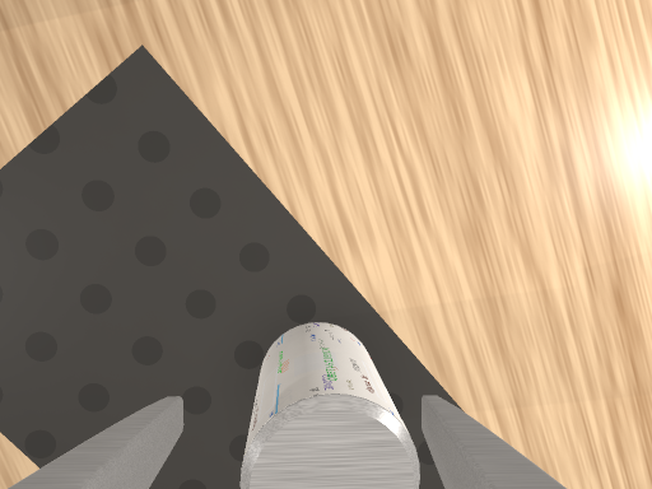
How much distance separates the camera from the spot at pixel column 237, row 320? 26.4cm
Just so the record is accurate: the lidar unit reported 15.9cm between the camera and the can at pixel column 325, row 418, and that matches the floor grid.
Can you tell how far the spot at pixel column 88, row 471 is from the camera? 10cm
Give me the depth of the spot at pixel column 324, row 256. 26.4cm
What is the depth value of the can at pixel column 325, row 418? 15.9cm
